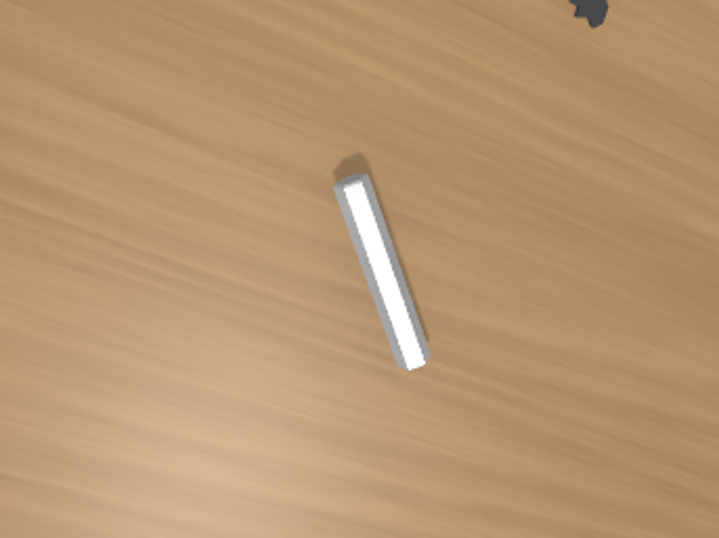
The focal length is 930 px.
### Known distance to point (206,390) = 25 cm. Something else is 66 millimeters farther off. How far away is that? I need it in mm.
316 millimeters

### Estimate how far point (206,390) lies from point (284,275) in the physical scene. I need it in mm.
38 millimeters

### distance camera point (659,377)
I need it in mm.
267 millimeters

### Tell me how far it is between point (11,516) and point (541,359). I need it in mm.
151 millimeters

